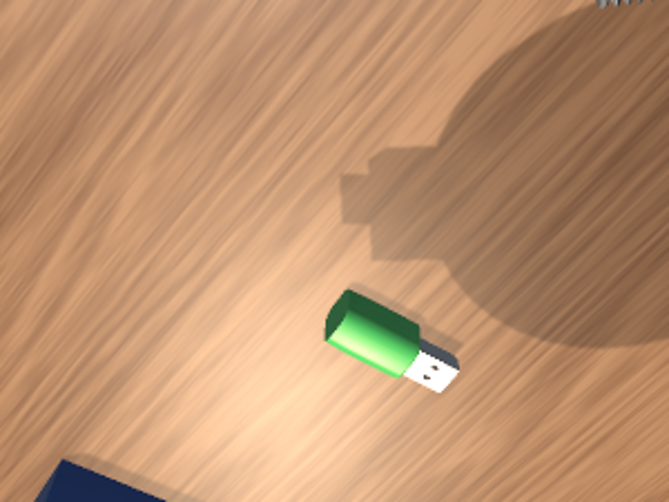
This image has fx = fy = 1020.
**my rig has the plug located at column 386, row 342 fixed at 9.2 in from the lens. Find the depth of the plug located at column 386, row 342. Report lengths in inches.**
9.2 in

